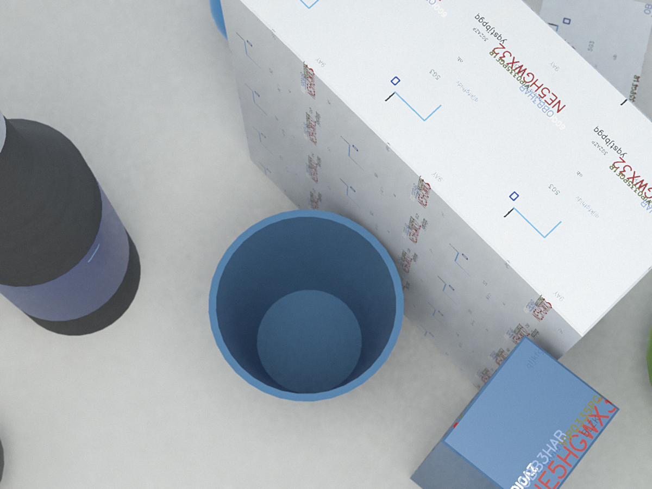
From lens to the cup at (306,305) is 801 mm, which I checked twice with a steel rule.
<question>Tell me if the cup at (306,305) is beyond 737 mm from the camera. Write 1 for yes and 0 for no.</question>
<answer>1</answer>
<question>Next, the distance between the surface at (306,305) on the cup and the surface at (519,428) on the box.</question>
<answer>Around 258 mm.</answer>
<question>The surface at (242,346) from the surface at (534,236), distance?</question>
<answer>Around 241 mm.</answer>
